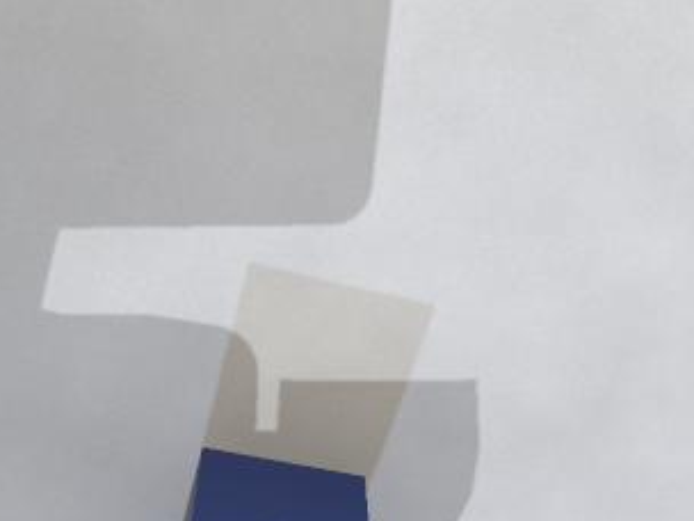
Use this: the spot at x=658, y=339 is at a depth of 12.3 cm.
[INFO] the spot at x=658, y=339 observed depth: 12.3 cm
